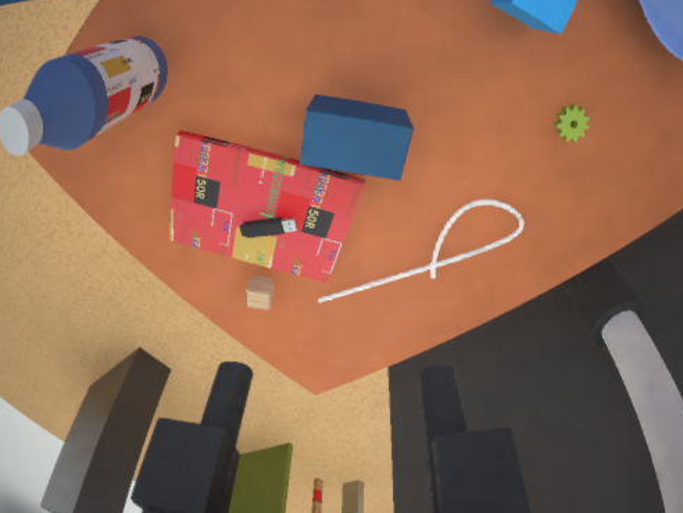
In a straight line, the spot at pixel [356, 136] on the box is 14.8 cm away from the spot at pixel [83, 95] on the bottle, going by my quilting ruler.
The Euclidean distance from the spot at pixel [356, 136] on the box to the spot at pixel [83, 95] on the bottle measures 14.8 cm.
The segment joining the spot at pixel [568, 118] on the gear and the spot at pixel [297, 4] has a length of 19.6 cm.
